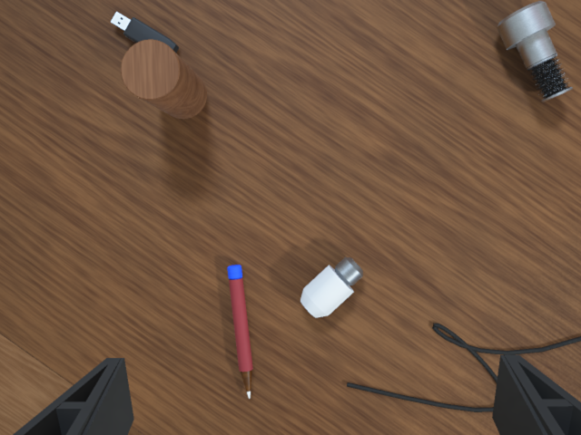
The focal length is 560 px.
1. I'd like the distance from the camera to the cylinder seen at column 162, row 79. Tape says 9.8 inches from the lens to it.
9.8 inches
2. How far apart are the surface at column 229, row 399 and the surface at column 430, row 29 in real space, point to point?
9 inches
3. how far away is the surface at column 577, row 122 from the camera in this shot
11.7 inches
